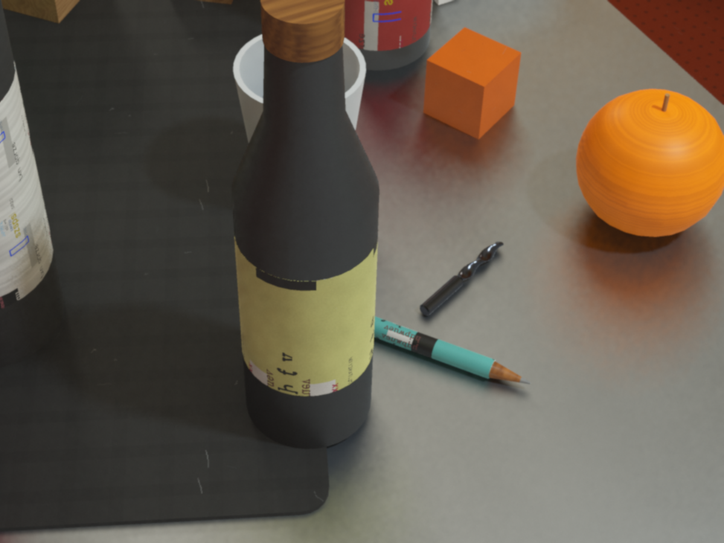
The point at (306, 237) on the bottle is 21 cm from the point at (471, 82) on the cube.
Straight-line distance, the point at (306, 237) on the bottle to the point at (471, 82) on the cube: 21 cm.
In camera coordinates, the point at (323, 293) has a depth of 44.4 cm.
